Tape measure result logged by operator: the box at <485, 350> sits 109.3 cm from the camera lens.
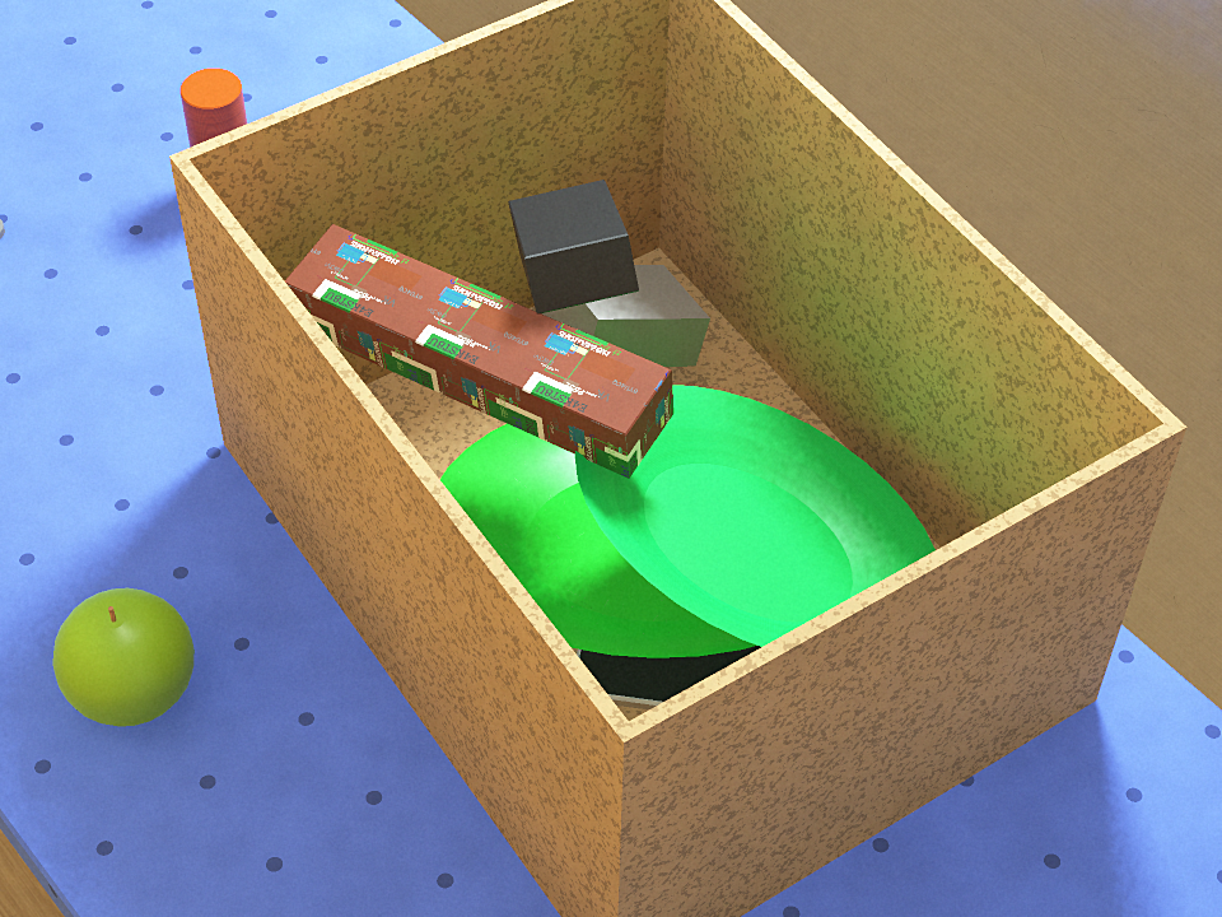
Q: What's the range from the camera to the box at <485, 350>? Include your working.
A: Depth = 109.3 cm (given)
No estimate is needed, so the answer is 109.3 cm.
